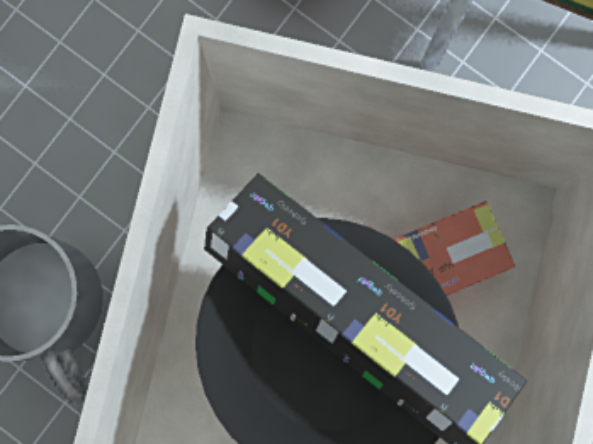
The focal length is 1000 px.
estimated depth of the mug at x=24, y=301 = 27.1 inches
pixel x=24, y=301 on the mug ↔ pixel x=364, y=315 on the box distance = 10.7 inches
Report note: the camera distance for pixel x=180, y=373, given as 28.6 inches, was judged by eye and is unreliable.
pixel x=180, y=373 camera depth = 26.9 inches
